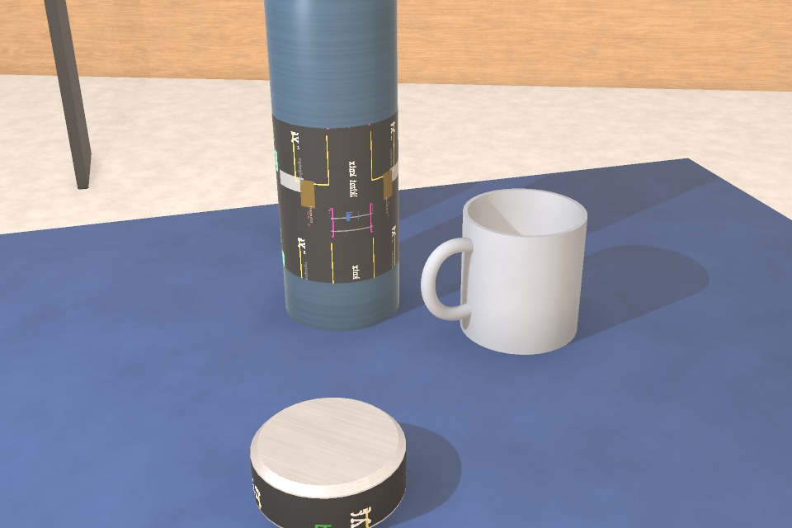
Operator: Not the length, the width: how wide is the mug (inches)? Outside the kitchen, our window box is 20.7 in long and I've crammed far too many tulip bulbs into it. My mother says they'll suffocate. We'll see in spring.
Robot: approximately 4.3 in
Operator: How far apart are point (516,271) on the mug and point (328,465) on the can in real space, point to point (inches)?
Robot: approximately 7.9 in
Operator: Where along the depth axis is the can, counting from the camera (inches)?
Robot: approximately 18.5 in
